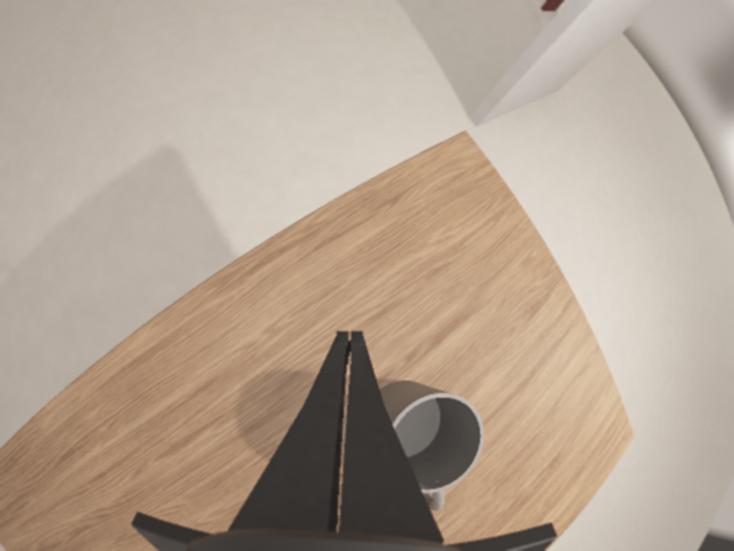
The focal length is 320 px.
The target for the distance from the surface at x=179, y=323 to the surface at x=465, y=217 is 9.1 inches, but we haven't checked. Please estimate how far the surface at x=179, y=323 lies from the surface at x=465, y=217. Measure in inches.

12.2 inches

